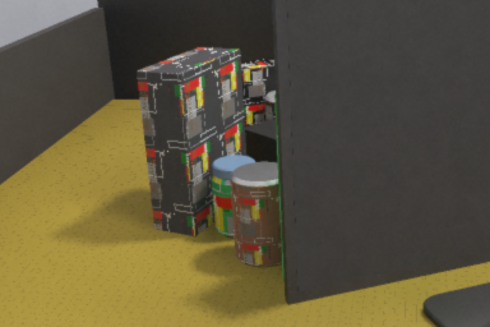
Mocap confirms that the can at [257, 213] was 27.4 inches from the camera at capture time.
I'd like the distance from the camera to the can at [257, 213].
27.4 inches
